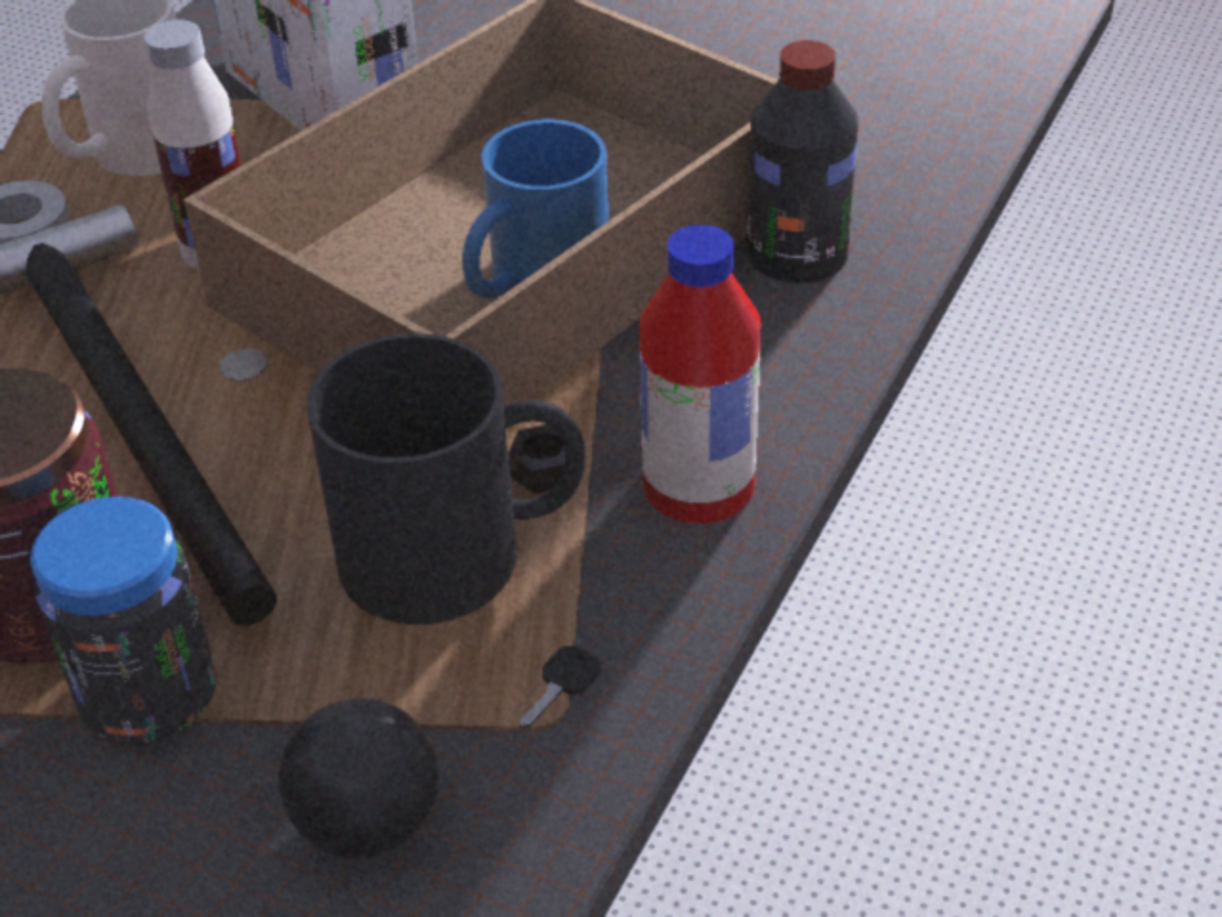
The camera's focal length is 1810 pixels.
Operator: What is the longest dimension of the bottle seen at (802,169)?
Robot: Around 0.139 m
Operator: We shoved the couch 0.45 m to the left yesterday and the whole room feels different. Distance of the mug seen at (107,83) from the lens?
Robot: Around 1.099 m
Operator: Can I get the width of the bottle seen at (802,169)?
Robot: Around 0.057 m
